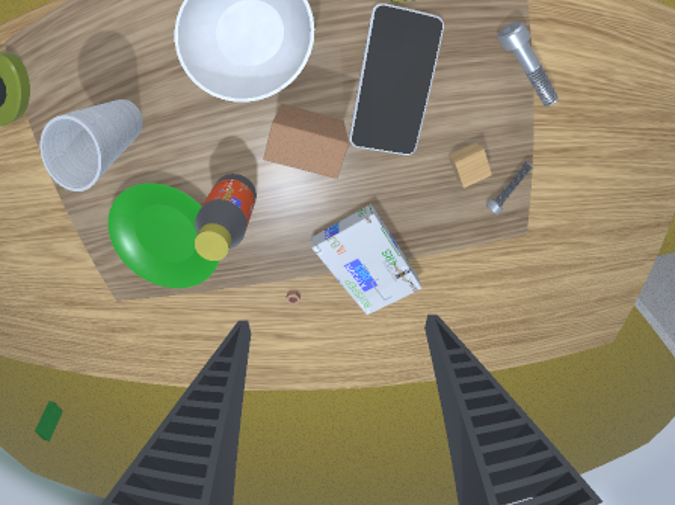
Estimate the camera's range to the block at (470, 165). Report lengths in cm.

34.5 centimeters

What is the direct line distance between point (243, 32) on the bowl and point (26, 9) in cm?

108.3 centimeters

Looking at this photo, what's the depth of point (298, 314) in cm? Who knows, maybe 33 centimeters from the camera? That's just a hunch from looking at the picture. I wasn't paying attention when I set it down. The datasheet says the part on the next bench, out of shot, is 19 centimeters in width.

48.3 centimeters

